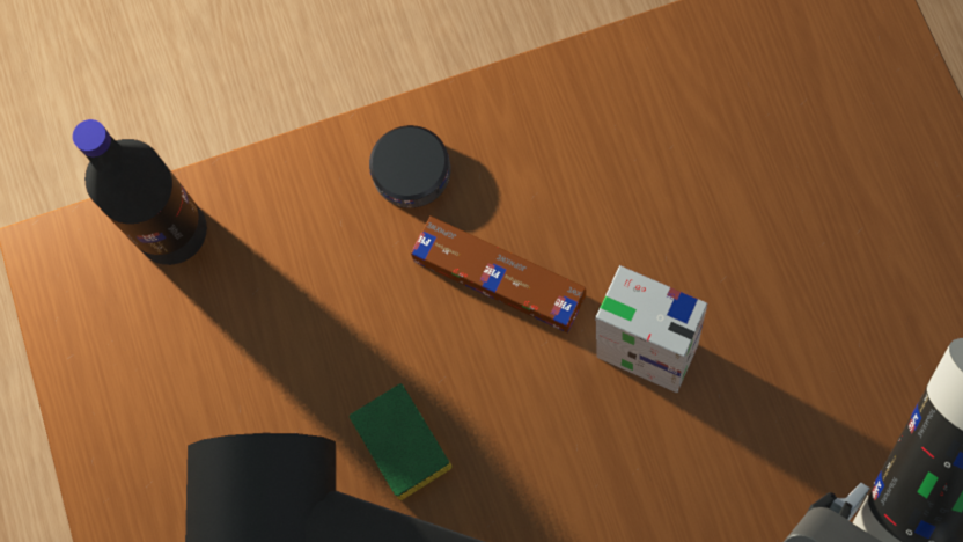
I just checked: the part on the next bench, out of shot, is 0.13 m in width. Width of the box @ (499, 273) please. roughly 0.05 m
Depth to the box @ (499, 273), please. roughly 1.72 m
